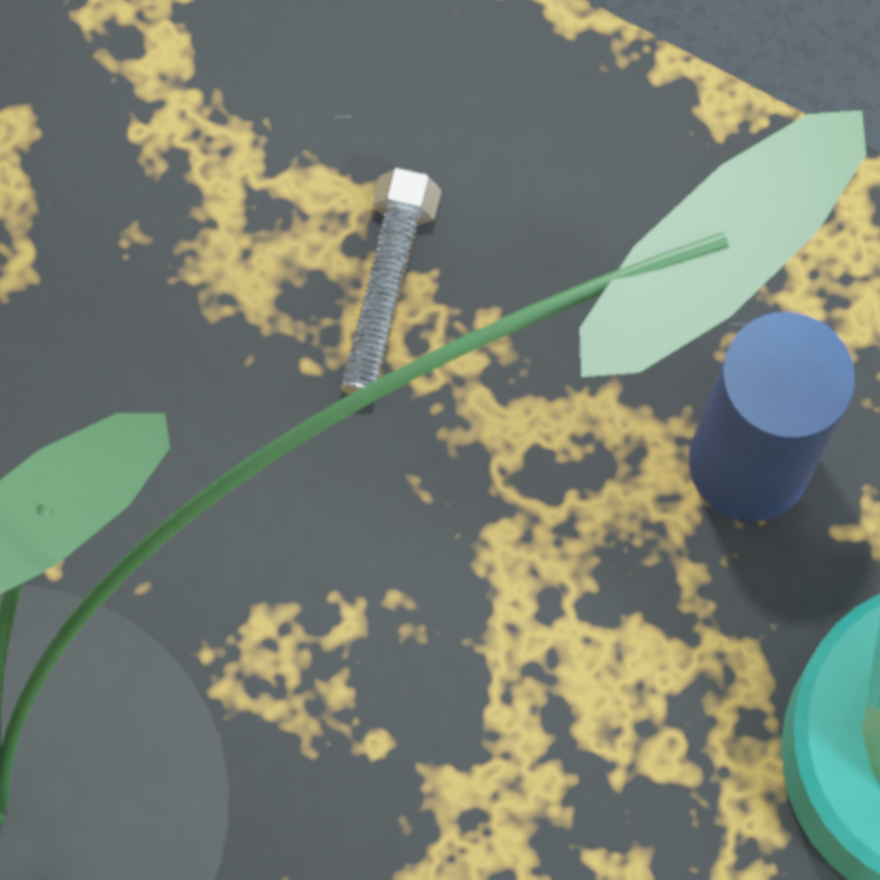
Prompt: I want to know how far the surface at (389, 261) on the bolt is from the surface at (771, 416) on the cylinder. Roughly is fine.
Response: Roughly 0.16 m.

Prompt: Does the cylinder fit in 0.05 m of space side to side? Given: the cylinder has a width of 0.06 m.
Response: No.

